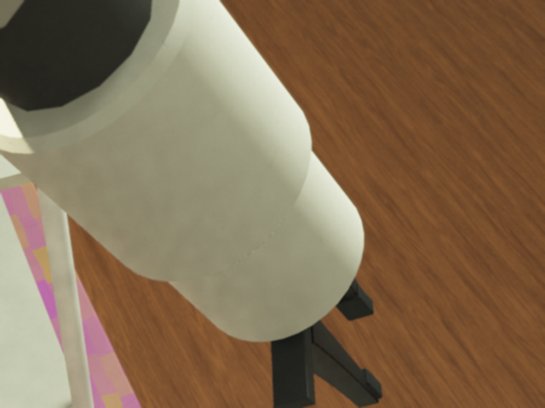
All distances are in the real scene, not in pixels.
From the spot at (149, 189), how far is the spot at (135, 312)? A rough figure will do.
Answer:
Approximately 192 cm
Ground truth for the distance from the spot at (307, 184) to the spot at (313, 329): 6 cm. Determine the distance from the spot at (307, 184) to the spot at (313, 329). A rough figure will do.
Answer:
6 cm
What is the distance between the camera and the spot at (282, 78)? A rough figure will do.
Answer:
Approximately 269 cm
